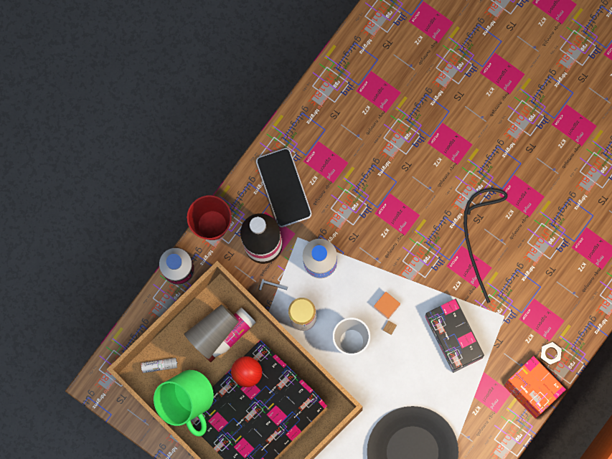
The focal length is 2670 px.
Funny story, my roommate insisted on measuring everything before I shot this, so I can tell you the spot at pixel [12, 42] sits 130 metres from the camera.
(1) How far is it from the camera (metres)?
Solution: I think there's been a mix-up: it looks like 6.3 metres, not 130 metres.
